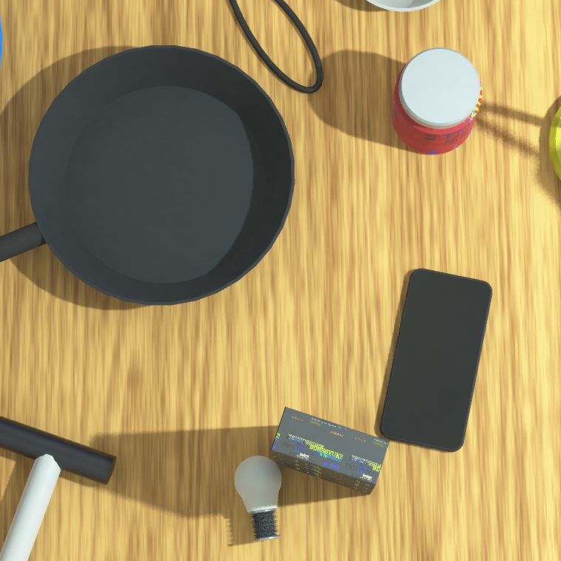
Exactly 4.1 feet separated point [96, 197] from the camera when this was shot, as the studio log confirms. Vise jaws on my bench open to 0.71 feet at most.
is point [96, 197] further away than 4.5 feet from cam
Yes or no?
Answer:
No
